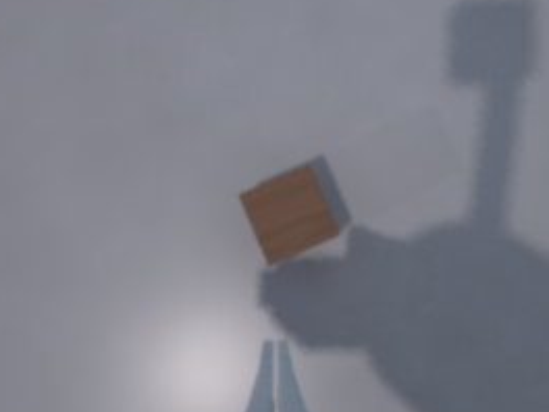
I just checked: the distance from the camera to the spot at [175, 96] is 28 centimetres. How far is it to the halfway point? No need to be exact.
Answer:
14 centimetres
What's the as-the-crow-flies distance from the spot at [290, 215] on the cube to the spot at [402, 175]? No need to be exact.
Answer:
6 centimetres
